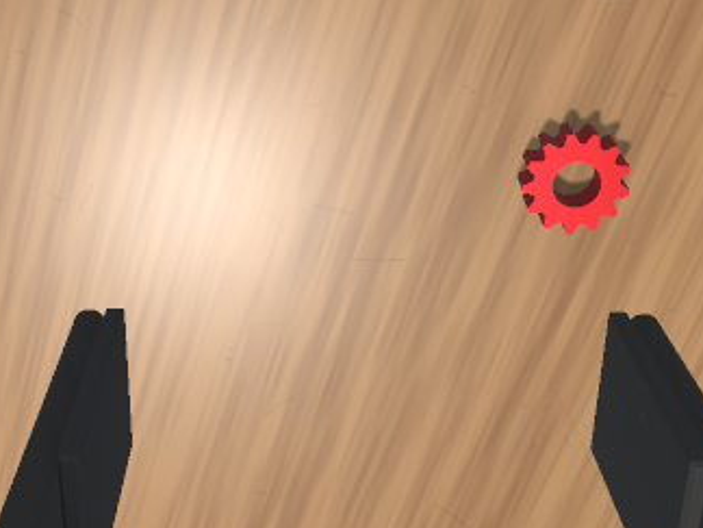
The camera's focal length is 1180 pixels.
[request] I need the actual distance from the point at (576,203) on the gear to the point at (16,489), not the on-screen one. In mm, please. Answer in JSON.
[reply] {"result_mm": 172}
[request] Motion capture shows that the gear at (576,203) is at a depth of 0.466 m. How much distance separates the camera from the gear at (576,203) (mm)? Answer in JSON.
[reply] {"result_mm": 466}
